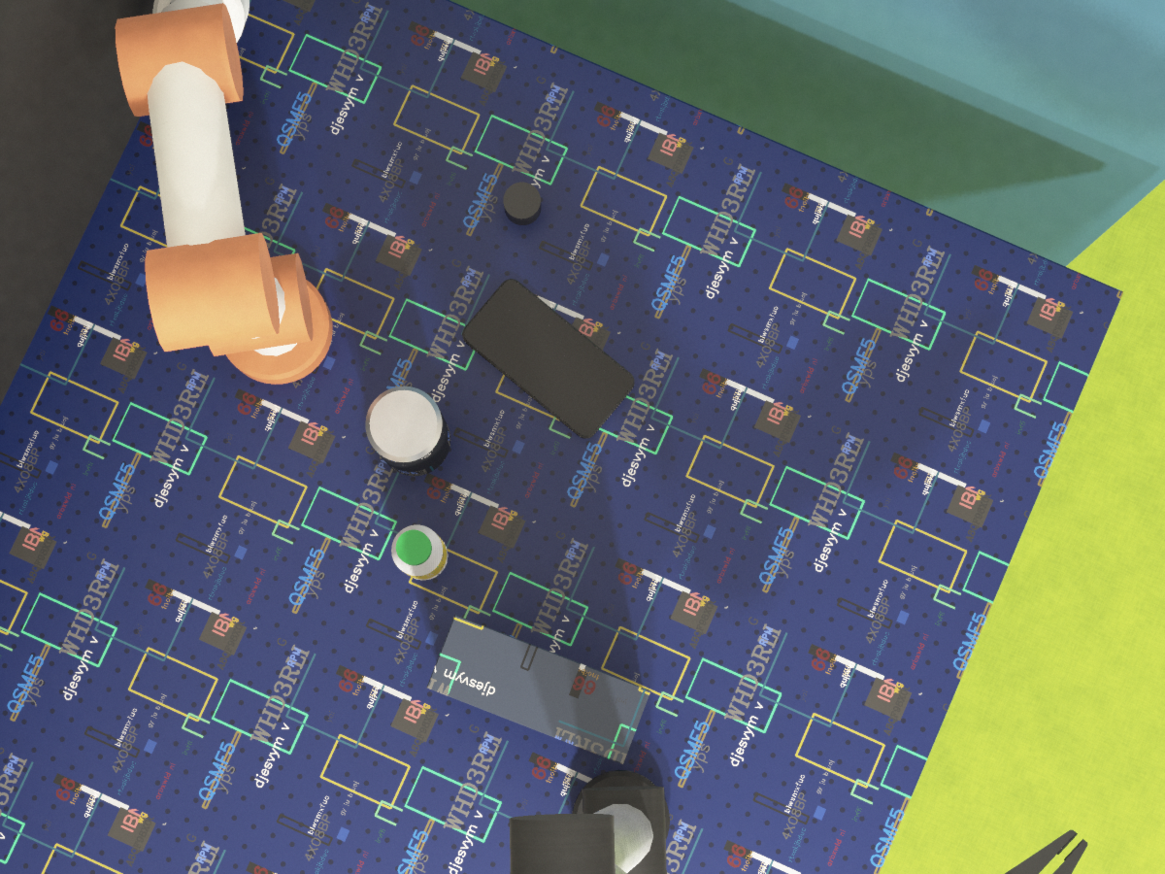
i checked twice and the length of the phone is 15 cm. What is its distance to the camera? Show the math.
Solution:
Actual size ~ 15.0 cm, as given
Opposite edges: (484, 305), (612, 411)
Apparent size = sqrt((612 - 484)**2 + (411 - 305)**2) = 166 px
Focal length ~ 2060 px
Depth = focal length * actual size / apparent size = 2060 * 15.0 / 166 = 186.1 cm
